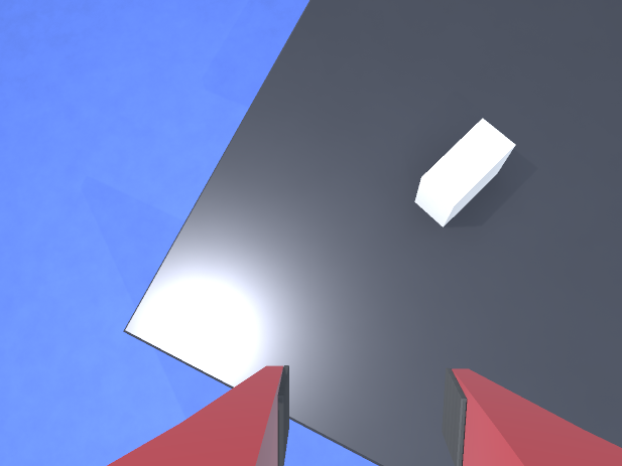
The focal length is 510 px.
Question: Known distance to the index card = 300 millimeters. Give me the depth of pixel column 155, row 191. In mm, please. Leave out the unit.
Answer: 1341

